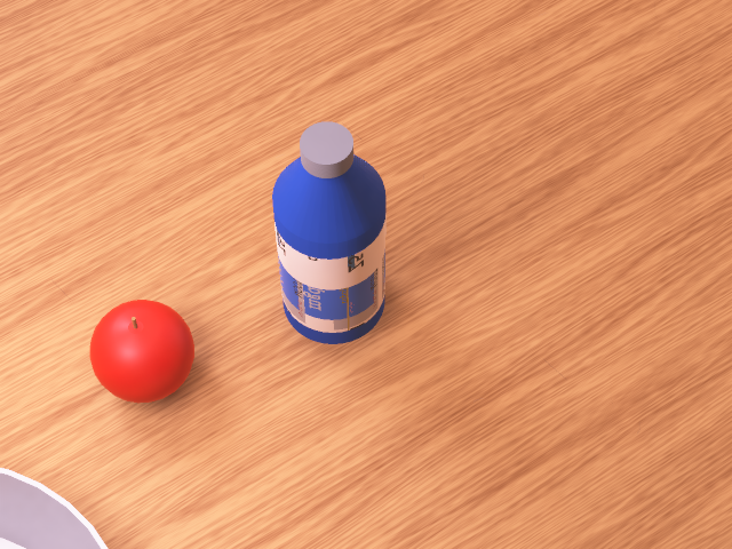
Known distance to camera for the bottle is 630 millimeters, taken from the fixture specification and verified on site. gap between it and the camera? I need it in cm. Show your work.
Distance = 63.0 cm (from the question)
No estimate is needed, so the answer is 63.0 cm.
